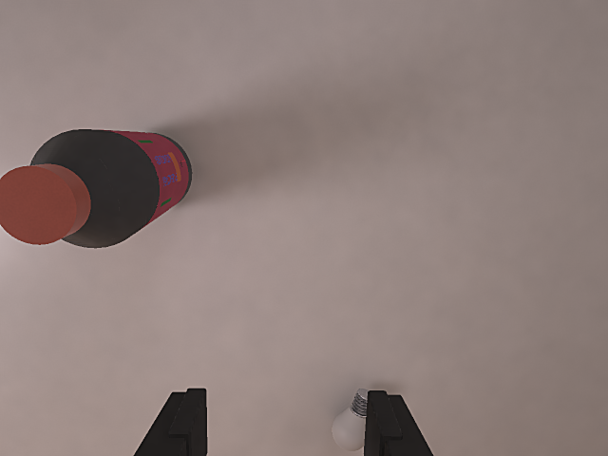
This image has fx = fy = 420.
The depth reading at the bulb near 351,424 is 14 inches.
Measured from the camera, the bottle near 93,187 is 7 inches away.
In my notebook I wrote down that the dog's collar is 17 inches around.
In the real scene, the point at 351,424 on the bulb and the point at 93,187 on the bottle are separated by 11 inches, point to point.
